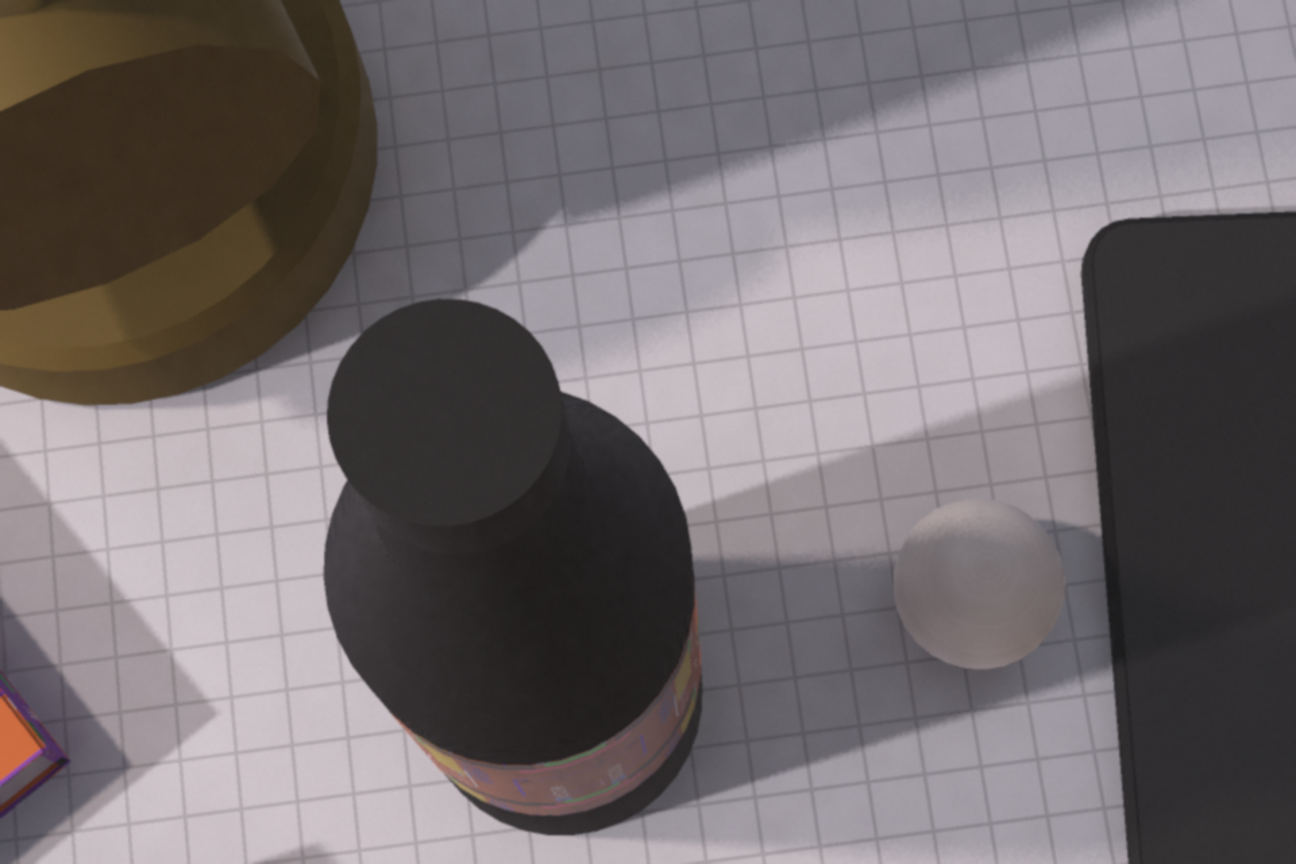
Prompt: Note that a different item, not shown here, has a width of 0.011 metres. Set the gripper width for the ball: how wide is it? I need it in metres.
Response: 0.035 metres

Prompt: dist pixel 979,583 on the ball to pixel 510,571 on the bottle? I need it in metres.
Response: 0.183 metres

